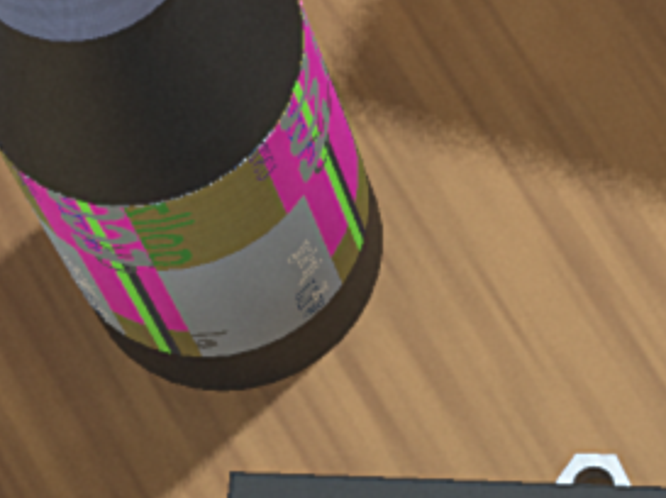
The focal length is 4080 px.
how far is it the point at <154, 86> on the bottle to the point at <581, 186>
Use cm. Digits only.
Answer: 10.7
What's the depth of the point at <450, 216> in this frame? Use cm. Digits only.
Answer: 60.1
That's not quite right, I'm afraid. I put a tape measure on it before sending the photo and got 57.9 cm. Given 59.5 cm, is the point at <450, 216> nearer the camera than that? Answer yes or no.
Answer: yes
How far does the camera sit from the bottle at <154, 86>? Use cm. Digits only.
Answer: 49.2
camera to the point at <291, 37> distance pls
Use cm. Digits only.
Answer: 50.8
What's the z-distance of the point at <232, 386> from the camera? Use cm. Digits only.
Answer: 57.3
